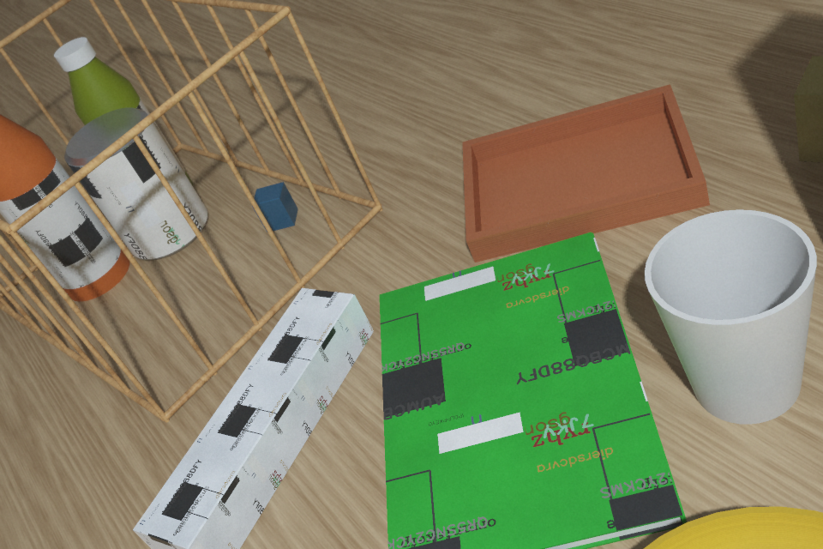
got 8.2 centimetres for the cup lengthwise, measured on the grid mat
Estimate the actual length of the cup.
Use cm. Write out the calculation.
True size ≈ 8.2 cm (your figure)
So the length is 8.2 cm.
